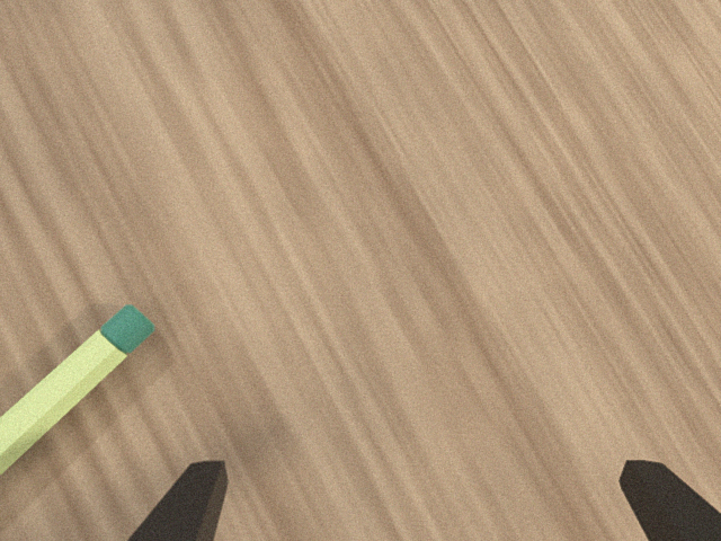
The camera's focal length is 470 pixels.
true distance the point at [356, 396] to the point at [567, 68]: 15.1 cm.
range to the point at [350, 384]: 13.7 cm.
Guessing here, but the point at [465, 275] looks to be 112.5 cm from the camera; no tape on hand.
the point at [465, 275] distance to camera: 15.3 cm.
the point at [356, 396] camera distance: 13.6 cm.
